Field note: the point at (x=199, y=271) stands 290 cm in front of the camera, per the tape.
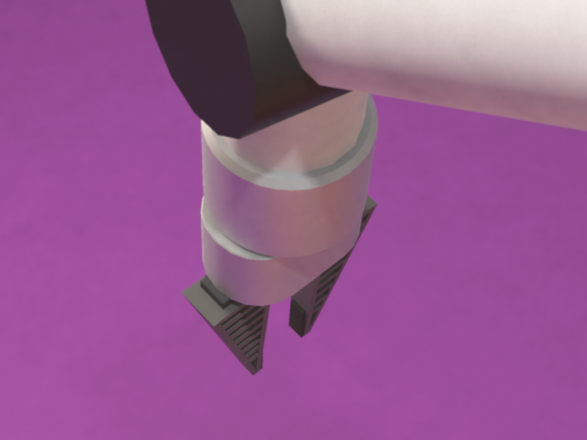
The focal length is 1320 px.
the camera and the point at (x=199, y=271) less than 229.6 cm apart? no
